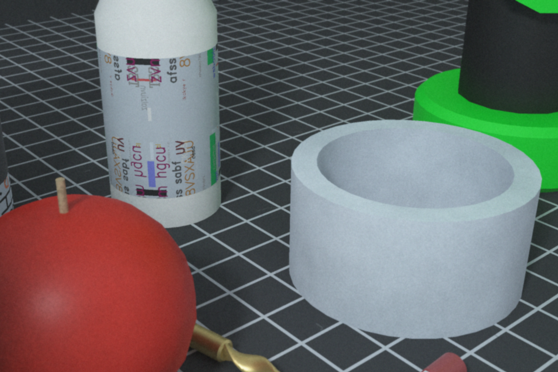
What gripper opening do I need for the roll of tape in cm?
roughly 9 centimeters
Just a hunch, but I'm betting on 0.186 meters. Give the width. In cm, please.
roughly 9 centimeters
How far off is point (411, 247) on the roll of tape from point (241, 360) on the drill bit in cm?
roughly 6.9 centimeters
